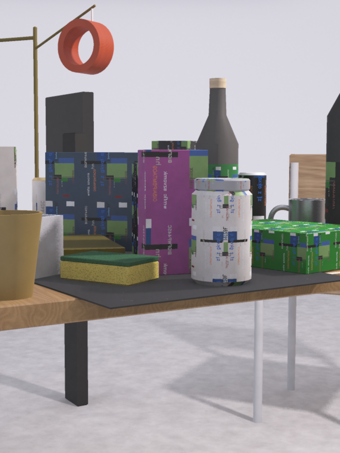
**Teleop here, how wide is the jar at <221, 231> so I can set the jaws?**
Roughly 7.6 centimeters.

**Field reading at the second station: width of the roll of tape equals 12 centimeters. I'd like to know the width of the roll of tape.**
12 centimeters

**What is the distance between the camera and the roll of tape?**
Depth: 164.4 centimeters.

